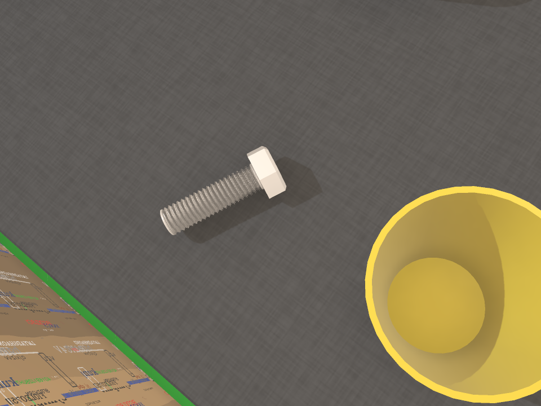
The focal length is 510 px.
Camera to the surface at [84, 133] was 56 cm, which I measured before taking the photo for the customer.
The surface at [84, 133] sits 56 cm from the camera.
